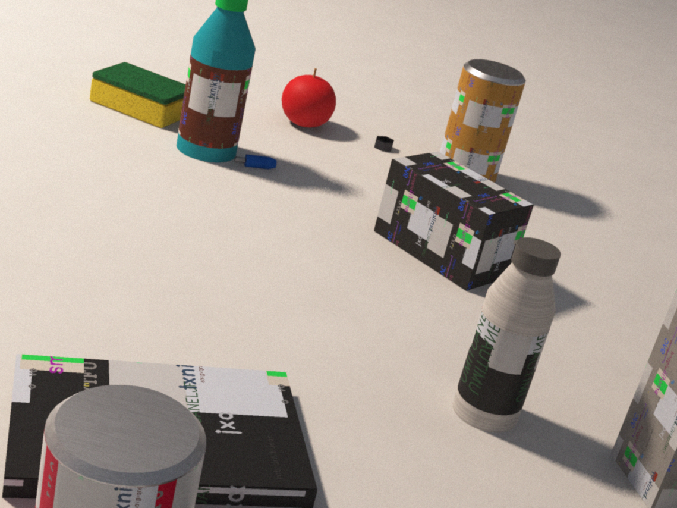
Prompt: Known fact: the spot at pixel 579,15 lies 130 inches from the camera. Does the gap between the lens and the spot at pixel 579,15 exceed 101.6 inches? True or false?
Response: true

